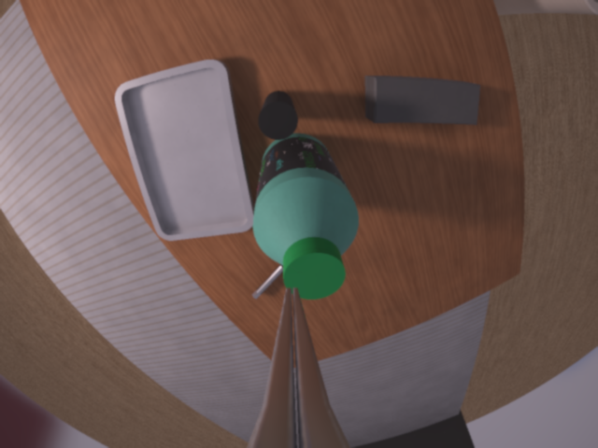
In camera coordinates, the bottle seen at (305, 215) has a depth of 151mm.
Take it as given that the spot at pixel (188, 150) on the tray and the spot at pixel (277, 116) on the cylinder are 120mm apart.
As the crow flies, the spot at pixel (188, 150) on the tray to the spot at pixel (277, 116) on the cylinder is 120mm.
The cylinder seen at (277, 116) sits 171mm from the camera.
